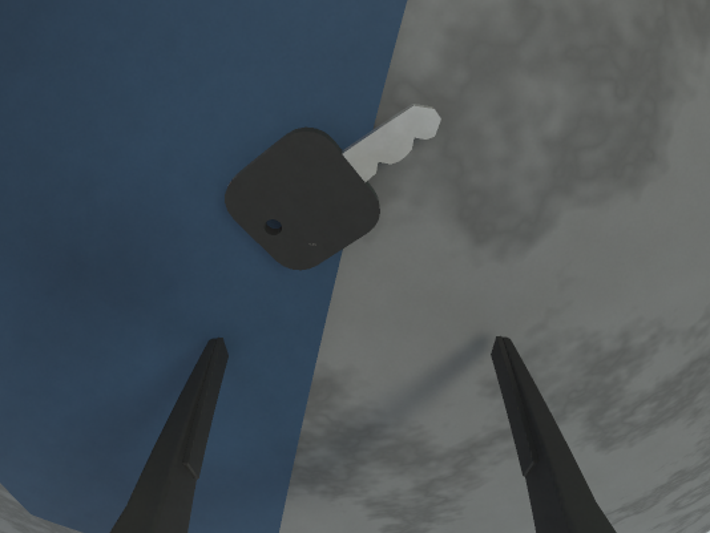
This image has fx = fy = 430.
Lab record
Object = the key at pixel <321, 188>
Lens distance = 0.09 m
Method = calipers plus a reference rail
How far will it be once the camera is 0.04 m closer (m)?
0.05

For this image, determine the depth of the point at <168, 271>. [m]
0.106

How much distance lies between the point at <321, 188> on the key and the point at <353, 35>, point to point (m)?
0.033

